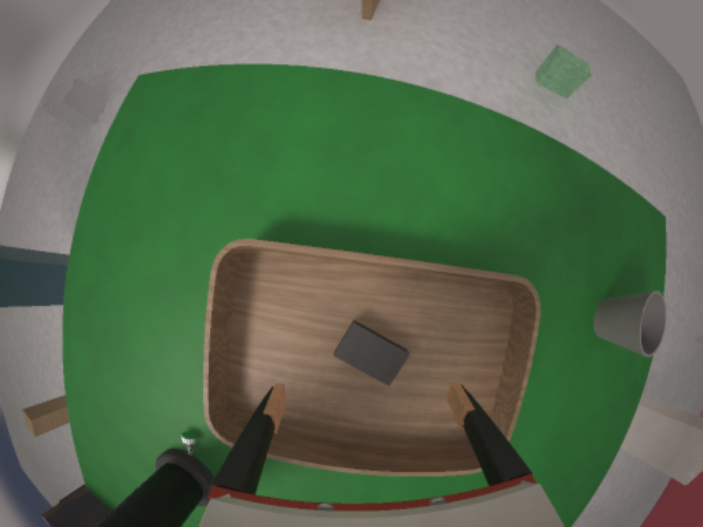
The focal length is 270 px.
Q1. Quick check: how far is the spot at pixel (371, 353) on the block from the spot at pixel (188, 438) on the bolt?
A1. A straight line from the spot at pixel (371, 353) on the block to the spot at pixel (188, 438) on the bolt would be 238 mm long.

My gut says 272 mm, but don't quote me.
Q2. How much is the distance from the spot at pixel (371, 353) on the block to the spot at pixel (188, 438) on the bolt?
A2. Measured in 3D, the distance from the spot at pixel (371, 353) on the block to the spot at pixel (188, 438) on the bolt is 238 mm.

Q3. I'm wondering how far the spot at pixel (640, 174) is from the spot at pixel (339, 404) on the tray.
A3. The Euclidean distance from the spot at pixel (339, 404) on the tray to the spot at pixel (640, 174) measures 2373 mm.

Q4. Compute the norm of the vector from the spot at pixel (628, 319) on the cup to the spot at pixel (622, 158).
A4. Measured in 3D, the distance from the spot at pixel (628, 319) on the cup to the spot at pixel (622, 158) is 1958 mm.

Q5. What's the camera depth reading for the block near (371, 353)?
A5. In camera coordinates, the block near (371, 353) has a depth of 228 mm.

